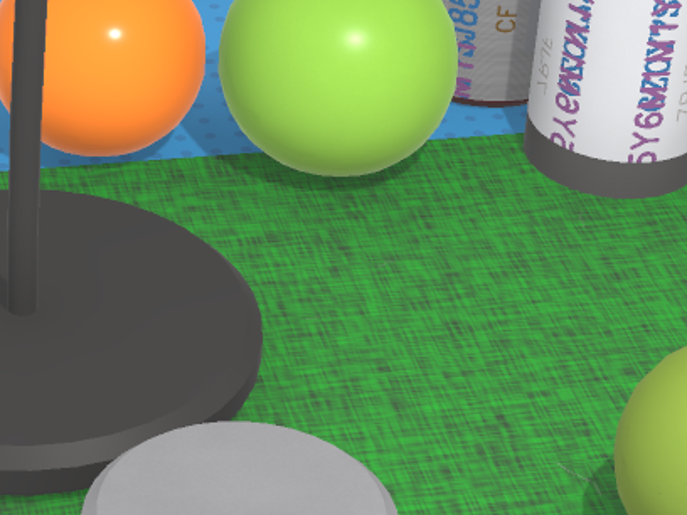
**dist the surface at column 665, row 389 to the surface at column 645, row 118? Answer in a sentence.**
The straight-line distance between the surface at column 665, row 389 and the surface at column 645, row 118 is 0.194 m.

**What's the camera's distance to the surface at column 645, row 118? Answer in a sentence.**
The depth at the surface at column 645, row 118 is 0.846 m.

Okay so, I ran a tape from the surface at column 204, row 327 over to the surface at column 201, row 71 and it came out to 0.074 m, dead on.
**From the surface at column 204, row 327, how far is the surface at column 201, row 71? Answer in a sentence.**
Between the surface at column 204, row 327 and the surface at column 201, row 71, the distance is 0.074 m.

